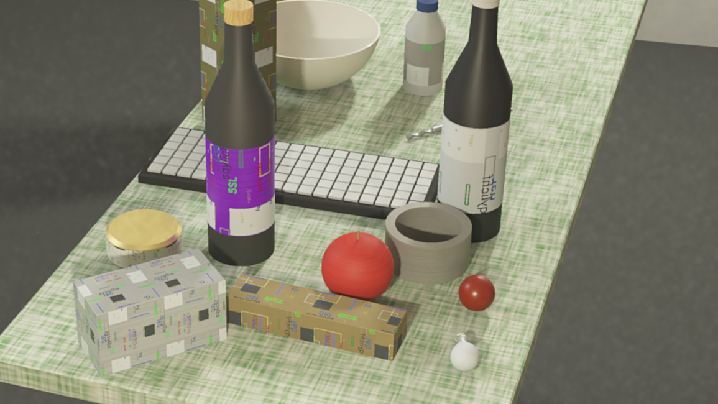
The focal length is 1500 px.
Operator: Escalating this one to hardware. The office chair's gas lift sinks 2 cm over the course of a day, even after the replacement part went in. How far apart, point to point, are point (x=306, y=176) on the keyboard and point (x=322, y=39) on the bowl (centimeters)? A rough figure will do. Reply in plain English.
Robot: In the real scene, point (x=306, y=176) on the keyboard and point (x=322, y=39) on the bowl are separated by 38 cm, point to point.
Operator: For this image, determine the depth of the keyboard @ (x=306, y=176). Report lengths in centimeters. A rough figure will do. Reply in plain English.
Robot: In camera coordinates, the keyboard @ (x=306, y=176) has a depth of 182 cm.
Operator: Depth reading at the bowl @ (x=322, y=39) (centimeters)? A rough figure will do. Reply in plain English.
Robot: The depth of the bowl @ (x=322, y=39) is 214 cm.
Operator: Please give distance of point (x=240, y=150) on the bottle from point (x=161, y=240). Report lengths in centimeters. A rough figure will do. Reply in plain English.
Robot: Going straight from point (x=240, y=150) on the bottle to point (x=161, y=240) covers 14 cm.
